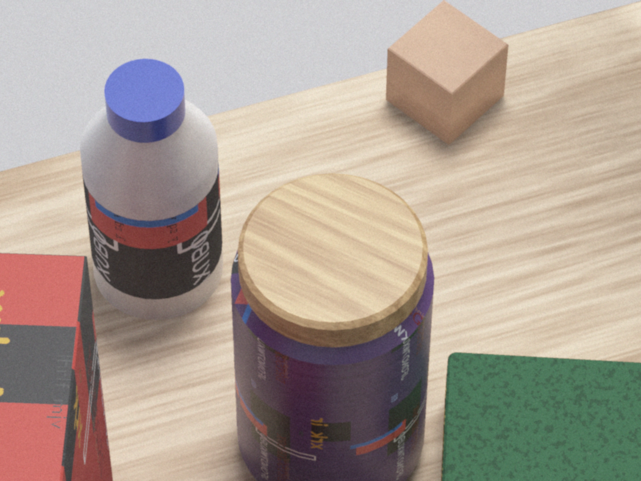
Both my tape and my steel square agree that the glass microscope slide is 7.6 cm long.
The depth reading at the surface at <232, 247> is 115 cm.
